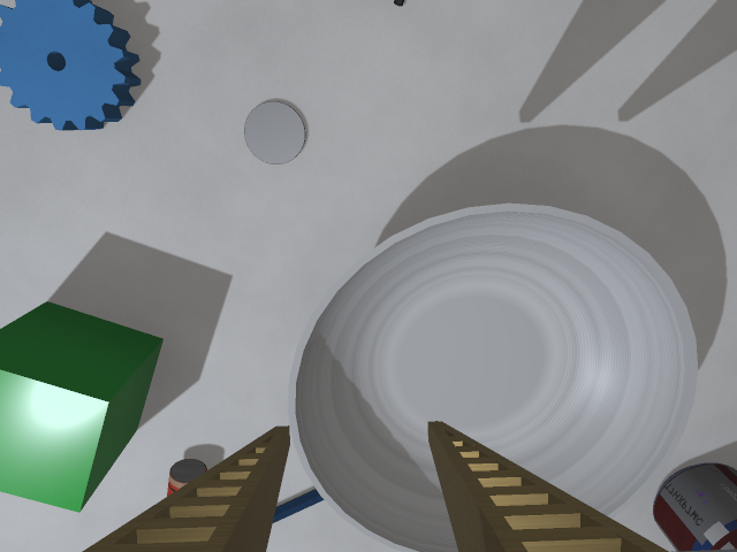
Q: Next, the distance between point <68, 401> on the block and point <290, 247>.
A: 10.6 cm
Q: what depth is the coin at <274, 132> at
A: 20.5 cm
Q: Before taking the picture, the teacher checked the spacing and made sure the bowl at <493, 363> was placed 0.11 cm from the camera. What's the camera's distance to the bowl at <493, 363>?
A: That 0.11 cm doesn't fit this picture. I'd estimate 24 cm.
